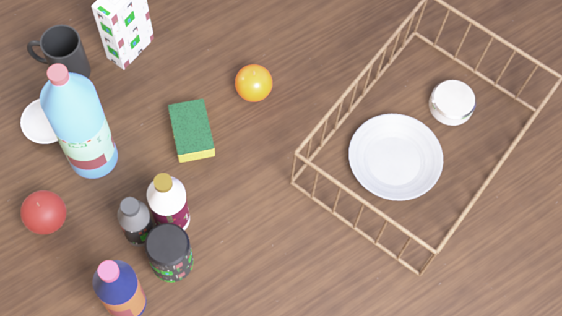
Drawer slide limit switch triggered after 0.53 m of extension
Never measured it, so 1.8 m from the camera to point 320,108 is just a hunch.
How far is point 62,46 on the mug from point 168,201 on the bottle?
My estimate is 0.43 m.

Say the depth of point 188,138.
Somewhere near 1.45 m.

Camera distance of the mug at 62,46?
1.51 m from the camera.

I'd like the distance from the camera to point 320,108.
That's 1.53 m.

